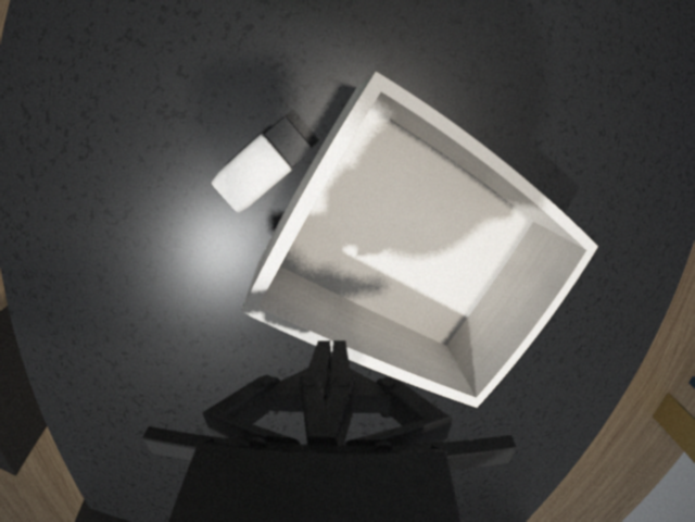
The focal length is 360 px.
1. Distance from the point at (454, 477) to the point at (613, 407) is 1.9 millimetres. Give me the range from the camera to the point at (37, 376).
Depth: 212 millimetres.
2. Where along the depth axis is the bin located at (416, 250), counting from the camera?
Roughly 200 millimetres from the viewpoint.
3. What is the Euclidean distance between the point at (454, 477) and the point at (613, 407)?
1.9 millimetres can't be right. It looks like about 190 millimetres.
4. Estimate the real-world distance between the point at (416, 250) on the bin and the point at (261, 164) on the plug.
Straight line: 96 millimetres.
